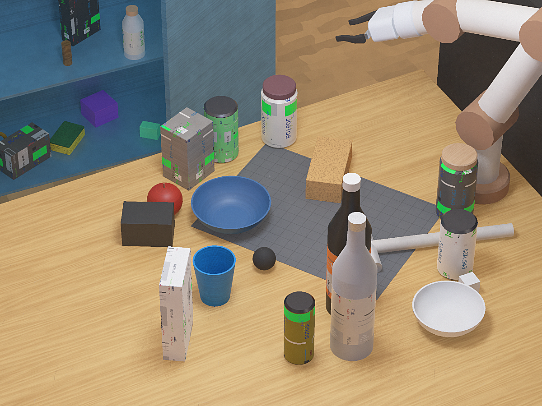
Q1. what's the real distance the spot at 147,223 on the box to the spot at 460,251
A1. approx. 57 cm

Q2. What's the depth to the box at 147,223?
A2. approx. 335 cm

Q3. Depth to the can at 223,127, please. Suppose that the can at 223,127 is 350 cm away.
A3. 350 cm

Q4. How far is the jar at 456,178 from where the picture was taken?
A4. approx. 335 cm

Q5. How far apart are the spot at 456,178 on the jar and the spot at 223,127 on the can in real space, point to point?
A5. approx. 47 cm

